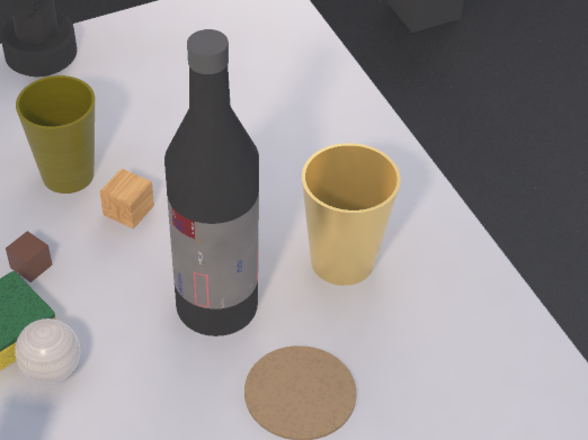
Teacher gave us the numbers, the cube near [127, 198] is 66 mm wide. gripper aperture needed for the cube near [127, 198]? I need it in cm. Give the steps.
Actual size ≈ 6.6 cm (as stated)
There's nothing to calculate: the width is 6.6 cm.
